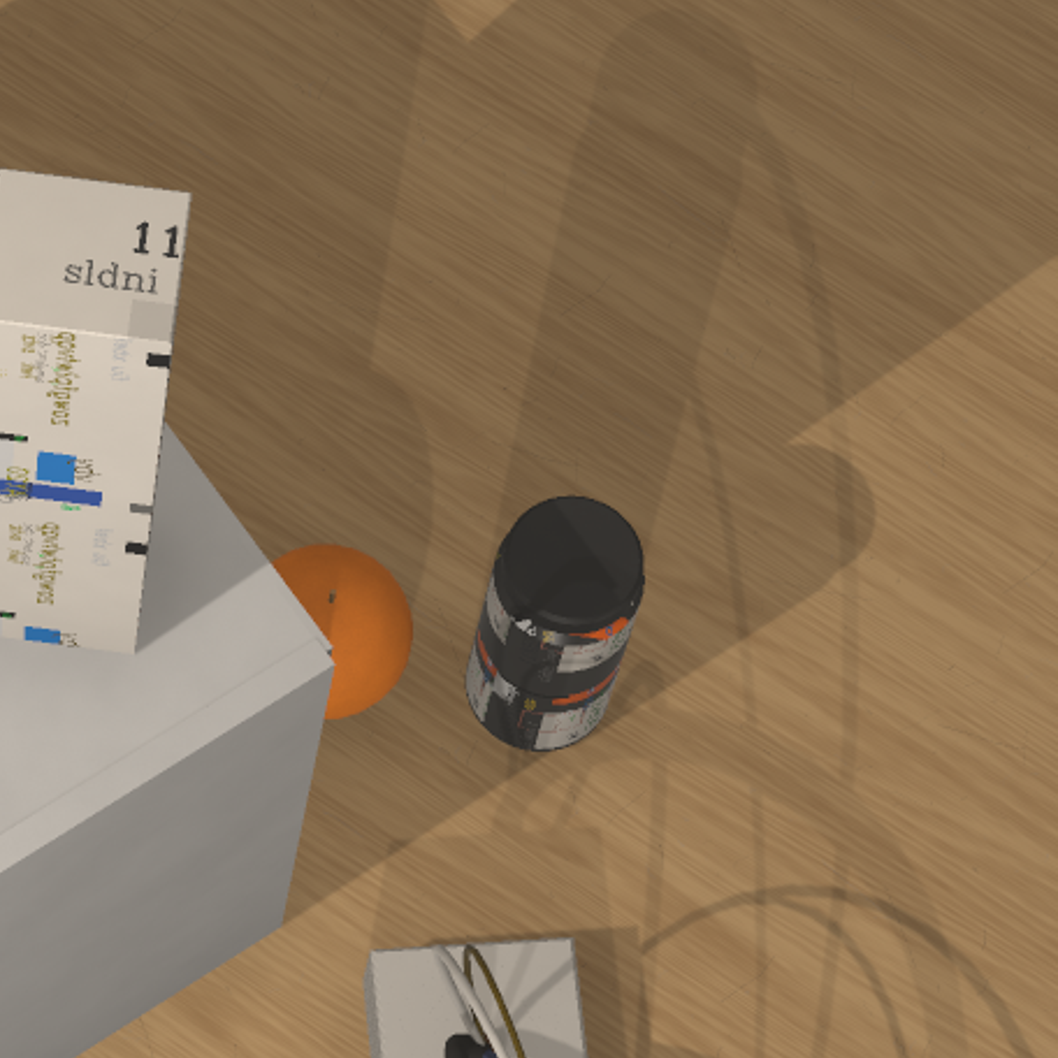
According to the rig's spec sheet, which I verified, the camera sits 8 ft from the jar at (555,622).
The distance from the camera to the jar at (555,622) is 8 ft.
